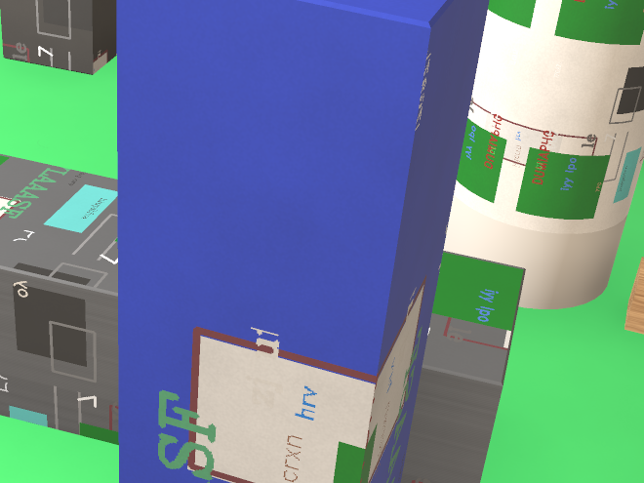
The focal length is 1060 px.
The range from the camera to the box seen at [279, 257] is 22.8 cm.
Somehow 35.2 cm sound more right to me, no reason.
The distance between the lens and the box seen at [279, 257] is 22.8 cm.
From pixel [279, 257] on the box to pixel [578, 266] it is 27.4 cm.
